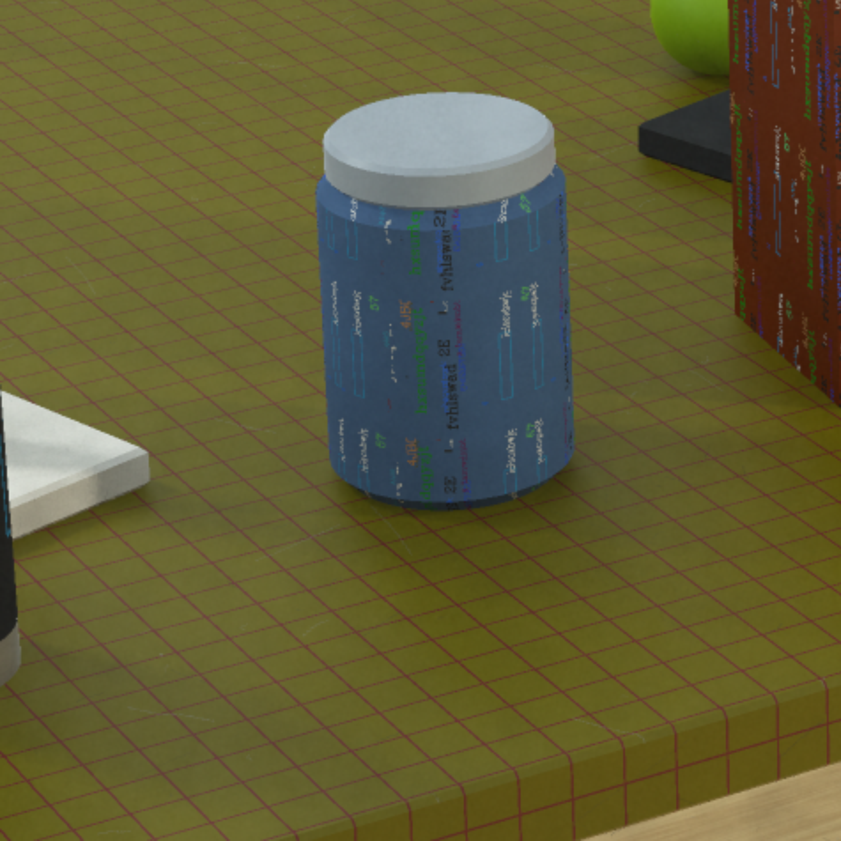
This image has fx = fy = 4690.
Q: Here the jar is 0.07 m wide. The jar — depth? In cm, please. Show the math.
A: True size ≈ 7.0 cm (from the question)
Edges: (323, 305), (569, 296)
Size in the image = √((569 − 323)² + (305 − 296)²) = 246 px
Depth = focal length × true size ÷ size in the image = 4690 × 7.0 ÷ 246 = 133.5 cm
